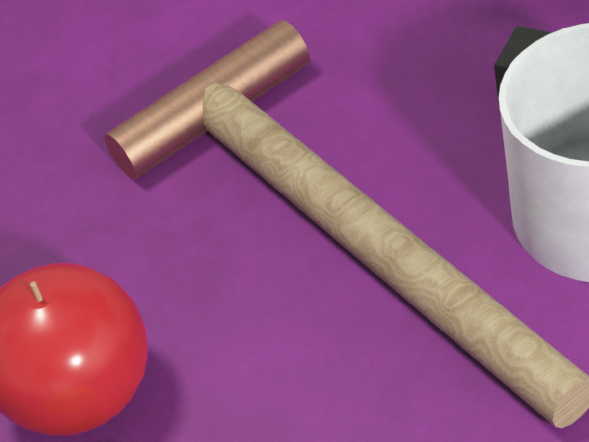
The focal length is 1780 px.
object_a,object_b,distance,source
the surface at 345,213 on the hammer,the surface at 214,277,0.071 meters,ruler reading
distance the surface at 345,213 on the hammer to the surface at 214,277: 0.071 meters
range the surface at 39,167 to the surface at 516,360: 0.287 meters
